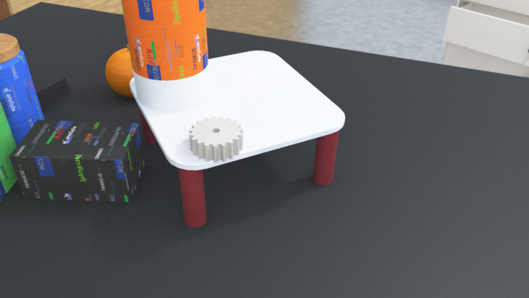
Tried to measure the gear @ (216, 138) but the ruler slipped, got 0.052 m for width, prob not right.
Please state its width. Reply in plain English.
Approximately 0.053 m.
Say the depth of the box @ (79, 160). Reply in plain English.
0.519 m, roughly.
